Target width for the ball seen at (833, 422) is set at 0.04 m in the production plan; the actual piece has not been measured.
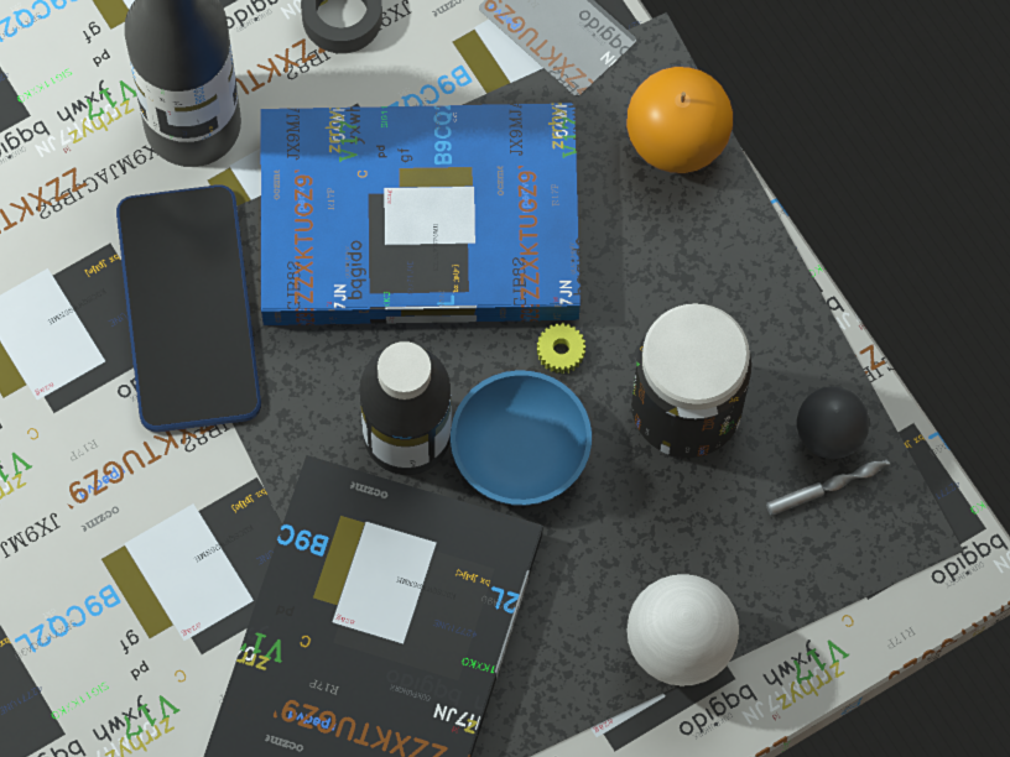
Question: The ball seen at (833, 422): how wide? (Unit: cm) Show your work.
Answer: Depth ≈ 217.6 cm
Endpoints: (797, 422), (869, 422)
Size in pixels = 869 - 797 = 72 px
Focal length ≈ 3730 px
Real size = depth * size in pixels / focal length = 217.6 * 72 / 3730 = 4.2 cm
